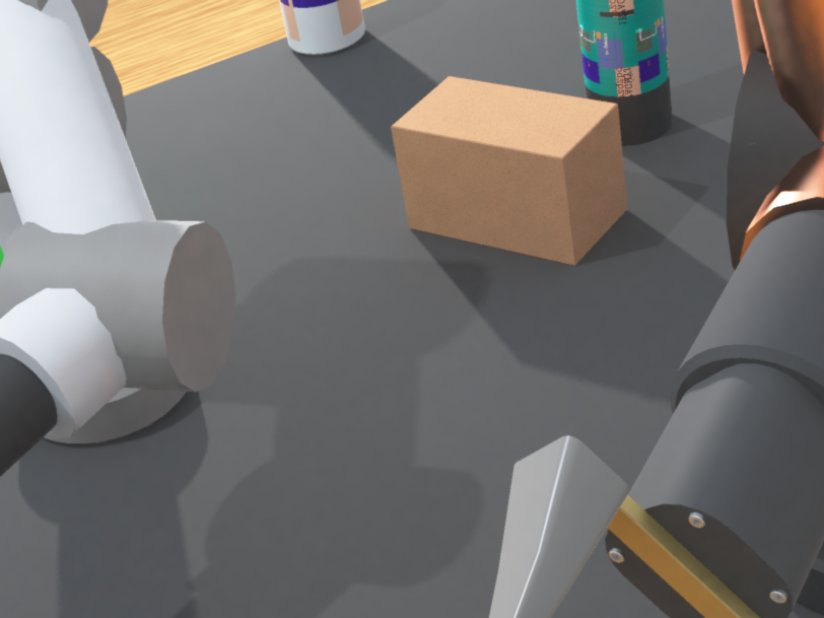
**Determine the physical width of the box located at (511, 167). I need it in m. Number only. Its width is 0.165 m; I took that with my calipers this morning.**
0.165

